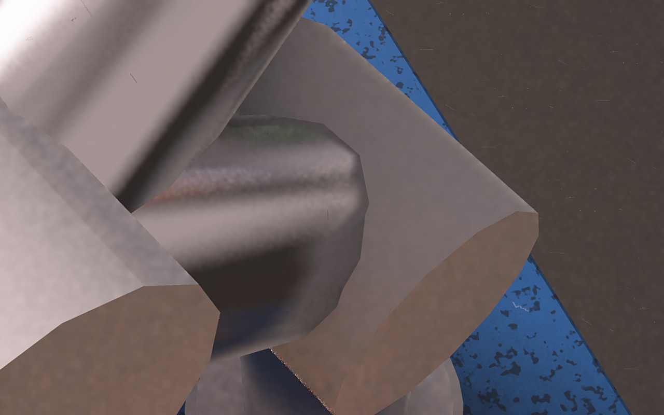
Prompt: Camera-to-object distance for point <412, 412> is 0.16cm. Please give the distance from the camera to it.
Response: About 48.4cm, going by the photo. Is 0.16cm a typo?

